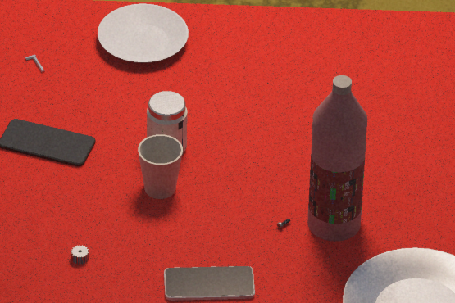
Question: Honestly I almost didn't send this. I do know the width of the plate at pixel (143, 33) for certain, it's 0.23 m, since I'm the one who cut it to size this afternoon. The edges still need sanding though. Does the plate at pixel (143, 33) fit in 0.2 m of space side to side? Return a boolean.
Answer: false

